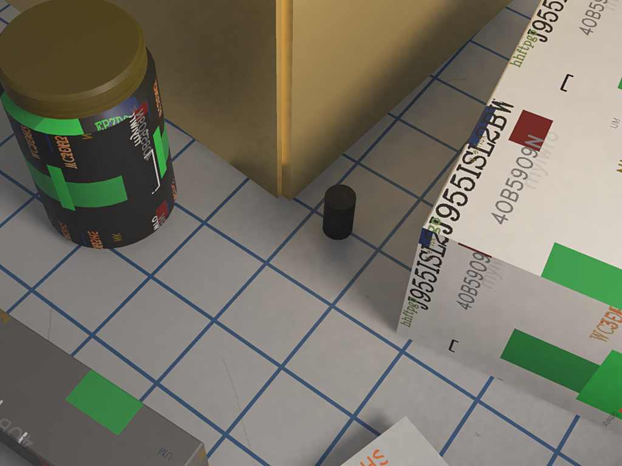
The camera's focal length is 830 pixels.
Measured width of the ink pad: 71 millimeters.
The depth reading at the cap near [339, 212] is 424 millimeters.
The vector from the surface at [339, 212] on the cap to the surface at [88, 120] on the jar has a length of 134 millimeters.
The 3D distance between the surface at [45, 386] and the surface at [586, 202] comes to 242 millimeters.
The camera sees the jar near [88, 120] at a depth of 357 millimeters.
